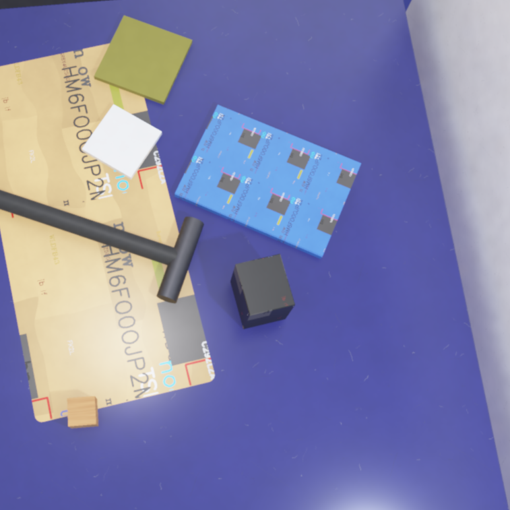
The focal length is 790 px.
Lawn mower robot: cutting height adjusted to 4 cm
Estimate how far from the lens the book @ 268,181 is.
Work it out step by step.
True span ≈ 20.8 cm
Edges: (195, 150), (341, 211)
Apparent span = √((341 − 195)² + (211 − 150)²) = 158 px
Distance = focal length × true span / apparent span = 790 × 20.8 / 158 = 104.0 cm
